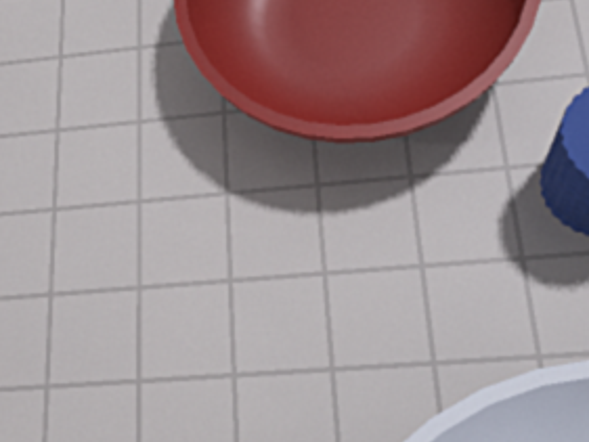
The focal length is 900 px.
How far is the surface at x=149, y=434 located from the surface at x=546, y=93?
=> Around 121 mm
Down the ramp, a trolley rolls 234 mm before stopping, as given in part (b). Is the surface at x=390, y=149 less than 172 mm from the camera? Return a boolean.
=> False
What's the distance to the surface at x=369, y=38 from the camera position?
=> Around 223 mm
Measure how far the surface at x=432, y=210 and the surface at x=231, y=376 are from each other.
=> Around 60 mm
